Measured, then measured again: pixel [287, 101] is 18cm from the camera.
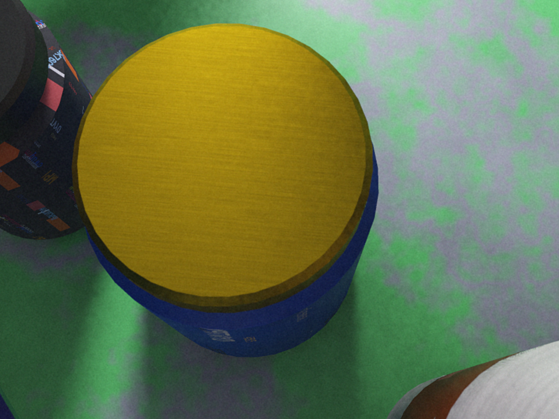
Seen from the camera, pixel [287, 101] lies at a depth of 18cm.
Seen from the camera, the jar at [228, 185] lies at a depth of 17.4cm.
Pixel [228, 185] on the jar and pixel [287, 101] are 2.6cm apart.
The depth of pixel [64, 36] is 31.4cm.
